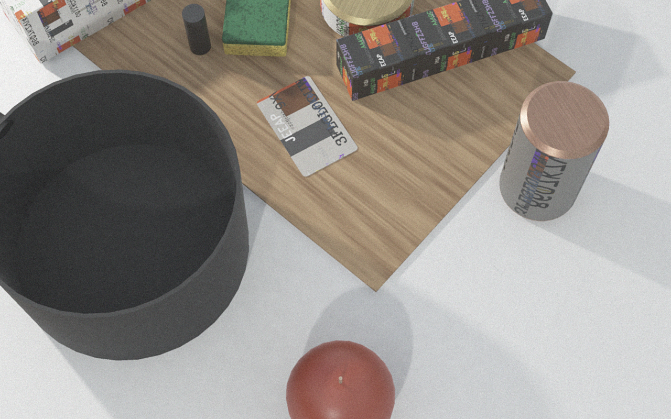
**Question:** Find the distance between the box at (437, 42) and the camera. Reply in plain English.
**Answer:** Measured from the camera, the box at (437, 42) is 0.893 metres away.

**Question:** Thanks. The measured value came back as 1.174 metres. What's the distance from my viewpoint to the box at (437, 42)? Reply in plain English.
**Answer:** The distance from the camera to the box at (437, 42) is 1.174 metres.

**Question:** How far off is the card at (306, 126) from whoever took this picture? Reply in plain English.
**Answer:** The range from the camera to the card at (306, 126) is 1.191 metres.

